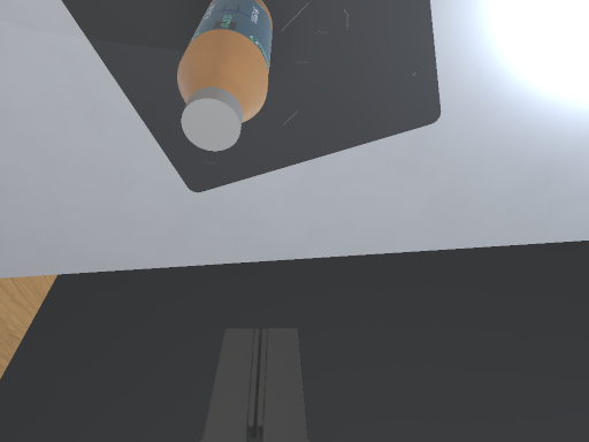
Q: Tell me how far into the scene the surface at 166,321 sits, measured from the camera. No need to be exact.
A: Approx. 0.72 metres
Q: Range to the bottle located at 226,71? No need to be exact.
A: Approx. 0.21 metres
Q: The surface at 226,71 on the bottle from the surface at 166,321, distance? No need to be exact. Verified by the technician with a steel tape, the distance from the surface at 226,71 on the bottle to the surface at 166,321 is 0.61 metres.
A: 0.61 metres
